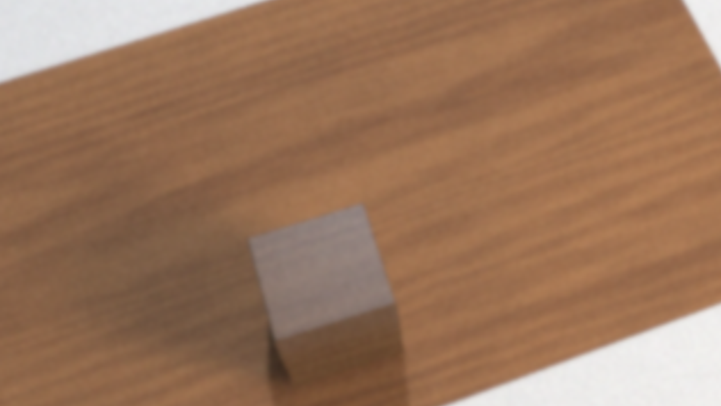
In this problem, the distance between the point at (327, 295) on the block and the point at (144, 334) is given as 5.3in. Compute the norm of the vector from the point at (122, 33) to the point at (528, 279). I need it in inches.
It comes to 11.6in.

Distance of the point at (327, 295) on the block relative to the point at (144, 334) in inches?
It comes to 5.3in.

